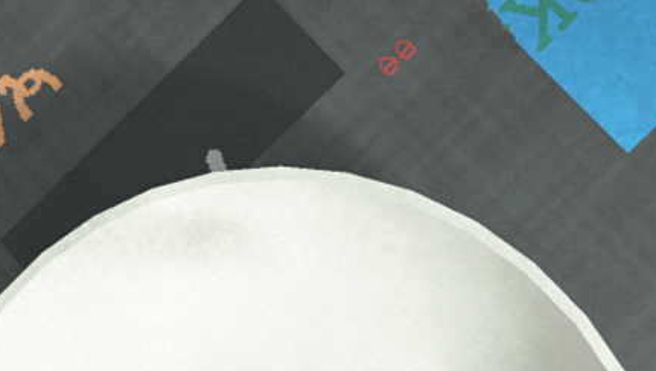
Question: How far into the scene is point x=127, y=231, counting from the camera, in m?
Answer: About 0.2 m.

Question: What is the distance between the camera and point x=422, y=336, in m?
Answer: About 0.21 m.

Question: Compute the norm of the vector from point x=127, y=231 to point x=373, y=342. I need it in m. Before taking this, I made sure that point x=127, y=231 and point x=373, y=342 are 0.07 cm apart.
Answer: It looks closer to 0.07 m, so I'd double-check that 0.07 cm.

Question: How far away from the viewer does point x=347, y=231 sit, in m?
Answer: About 0.2 m.

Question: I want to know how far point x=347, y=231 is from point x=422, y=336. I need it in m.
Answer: About 0.04 m.

